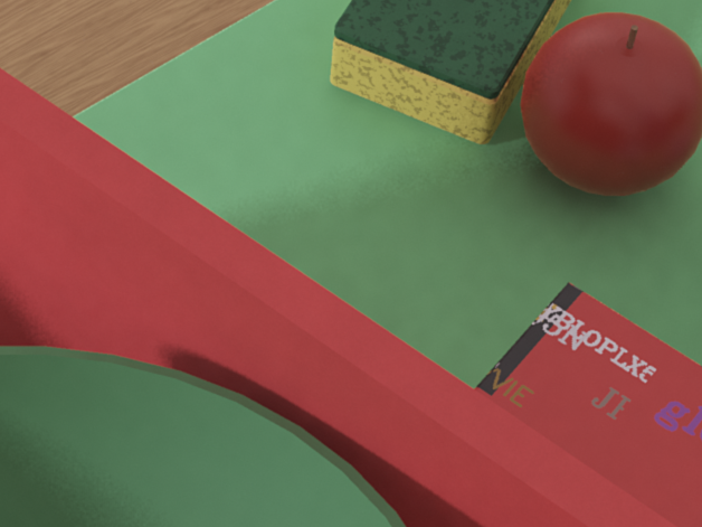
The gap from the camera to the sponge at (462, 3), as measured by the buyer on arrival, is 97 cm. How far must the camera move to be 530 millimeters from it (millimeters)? Going by the figure you gave, it's 440 millimeters.
